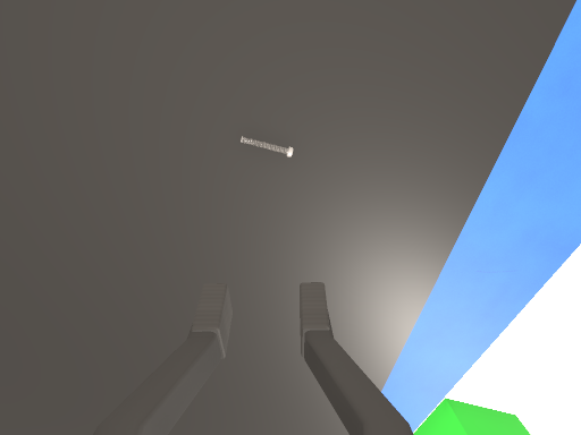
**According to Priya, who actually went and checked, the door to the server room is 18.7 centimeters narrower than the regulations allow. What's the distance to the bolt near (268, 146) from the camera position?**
approx. 15.6 centimeters

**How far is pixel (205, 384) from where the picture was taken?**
approx. 22.1 centimeters

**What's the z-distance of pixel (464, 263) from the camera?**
approx. 20.7 centimeters

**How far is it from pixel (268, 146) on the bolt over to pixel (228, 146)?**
approx. 1.9 centimeters

